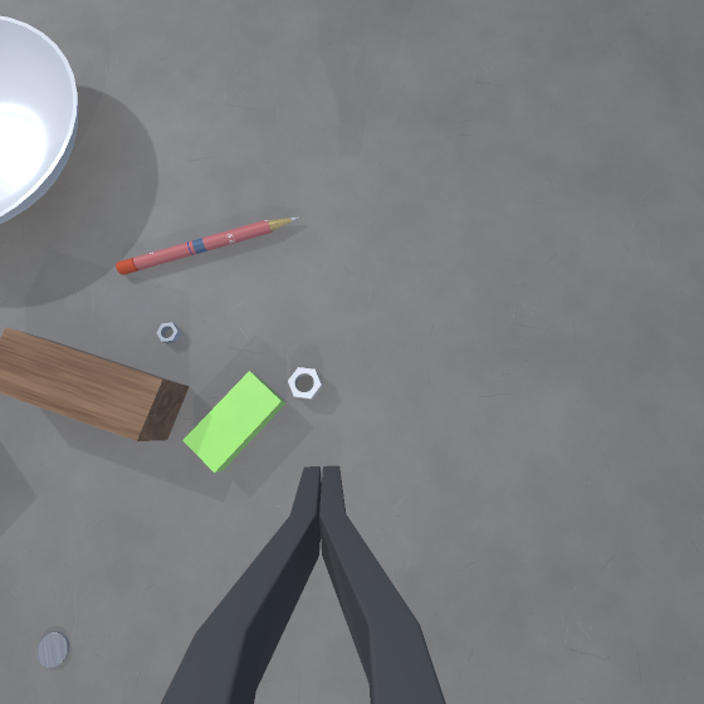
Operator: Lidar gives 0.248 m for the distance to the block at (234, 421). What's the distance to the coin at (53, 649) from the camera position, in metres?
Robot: 0.238
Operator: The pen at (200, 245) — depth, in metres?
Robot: 0.28
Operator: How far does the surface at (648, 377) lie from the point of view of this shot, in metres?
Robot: 0.261
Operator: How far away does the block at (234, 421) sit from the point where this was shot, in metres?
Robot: 0.248
